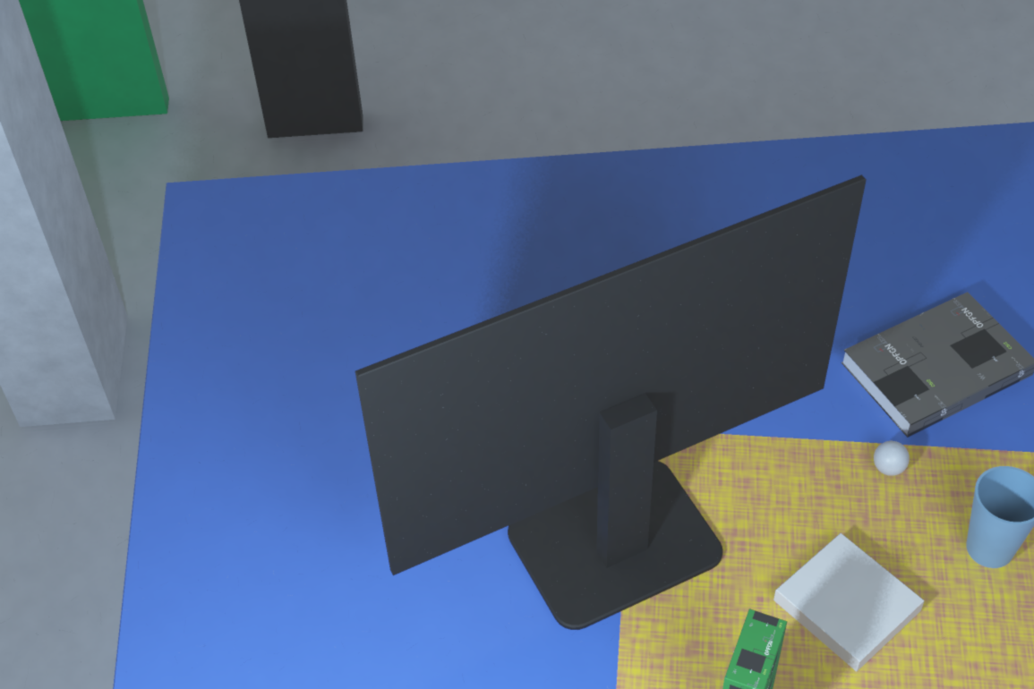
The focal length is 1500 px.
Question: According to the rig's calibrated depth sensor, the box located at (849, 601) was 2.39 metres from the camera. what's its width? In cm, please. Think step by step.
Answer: Depth ≈ 239.0 cm (your figure)
Endpoints: (806, 563), (891, 637)
Span in pixels = √((891 - 806)² + (637 - 563)²) = 113 px
True span = depth · span in pixels / focal length = 239.0 · 113 / 1500 = 18.0 cm
